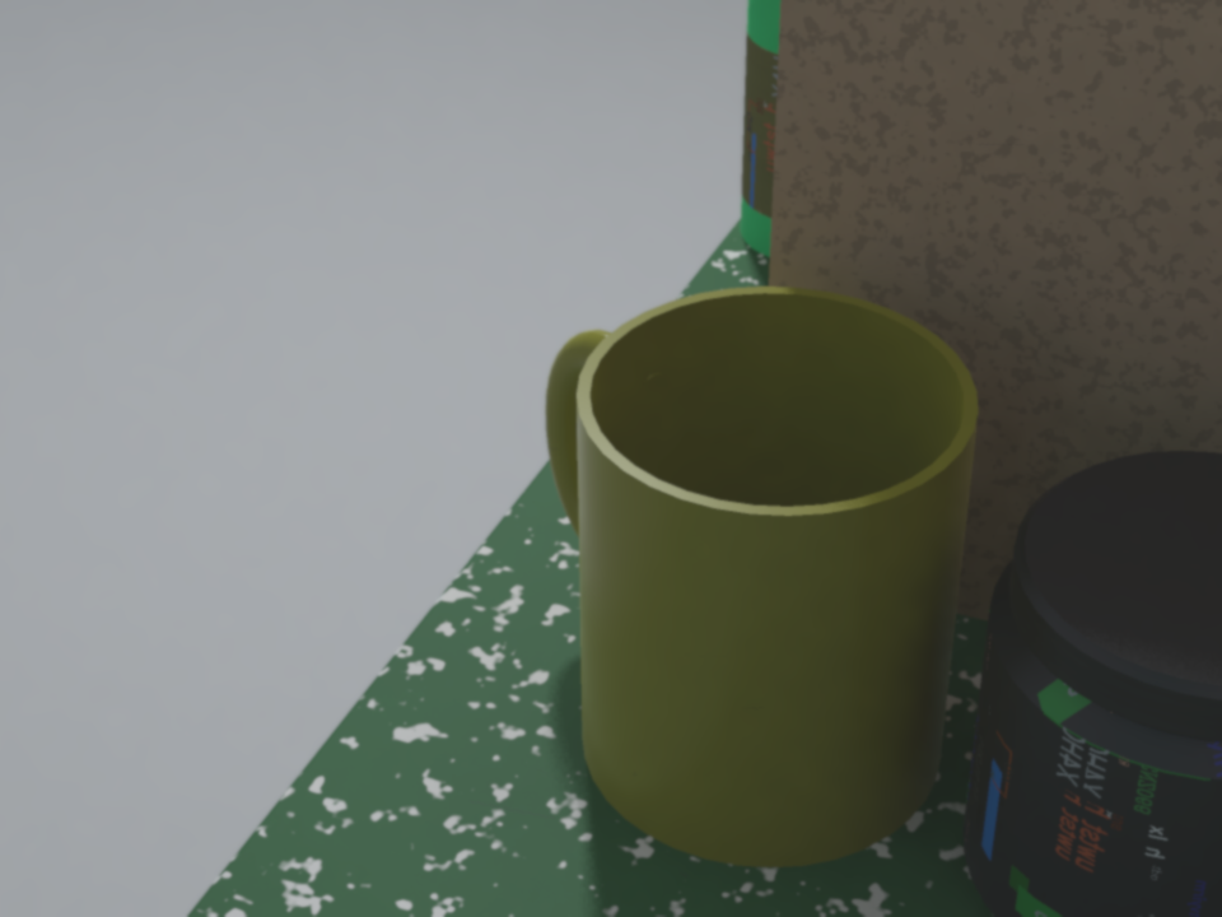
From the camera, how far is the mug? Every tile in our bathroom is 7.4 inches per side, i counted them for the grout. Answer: roughly 19.9 inches
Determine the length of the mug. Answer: roughly 5.4 inches
